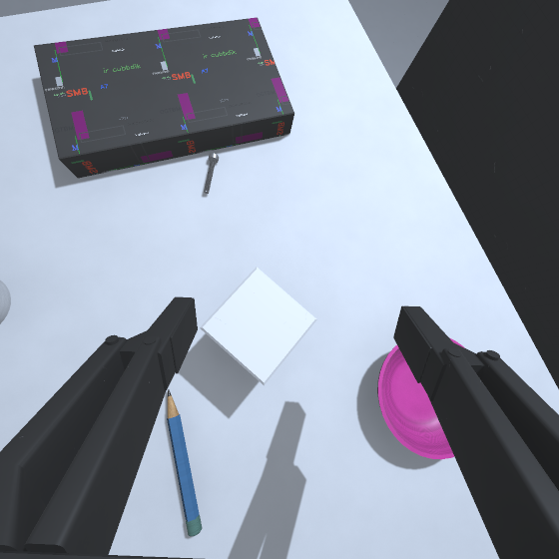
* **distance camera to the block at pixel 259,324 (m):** 0.198
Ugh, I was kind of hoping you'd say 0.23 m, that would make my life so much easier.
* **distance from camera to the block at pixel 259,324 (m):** 0.198
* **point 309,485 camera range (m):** 0.233
